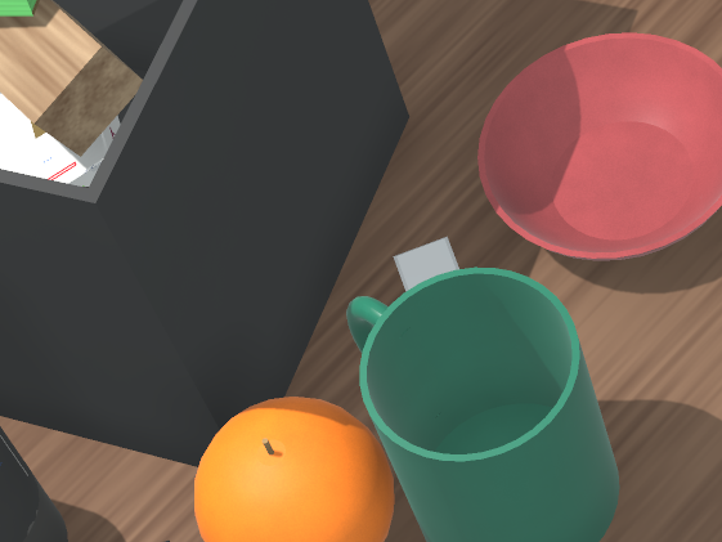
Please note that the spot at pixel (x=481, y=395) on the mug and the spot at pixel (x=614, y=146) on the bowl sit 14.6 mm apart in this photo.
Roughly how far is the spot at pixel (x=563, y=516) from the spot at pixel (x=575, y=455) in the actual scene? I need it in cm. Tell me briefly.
Around 3.5 centimetres.
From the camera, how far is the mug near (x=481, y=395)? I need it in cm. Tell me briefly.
114.2 centimetres from the camera.
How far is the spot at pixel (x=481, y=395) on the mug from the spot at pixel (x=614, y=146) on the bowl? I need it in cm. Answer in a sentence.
That 14.6 mm doesn't fit this picture. I'd estimate 14.6 centimetres.
